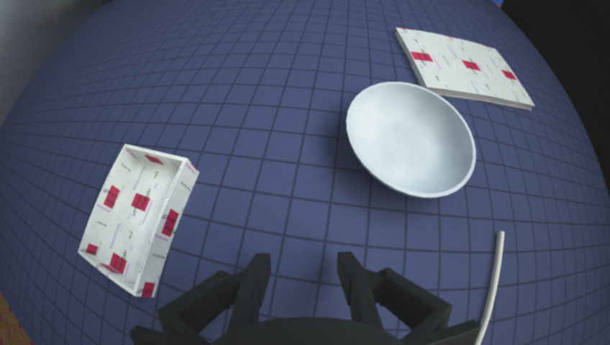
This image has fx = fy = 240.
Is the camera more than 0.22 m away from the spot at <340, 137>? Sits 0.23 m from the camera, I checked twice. yes
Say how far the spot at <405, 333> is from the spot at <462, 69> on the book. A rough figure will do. Straight-line distance, the spot at <462, 69> on the book to the spot at <405, 333>: 0.34 m.
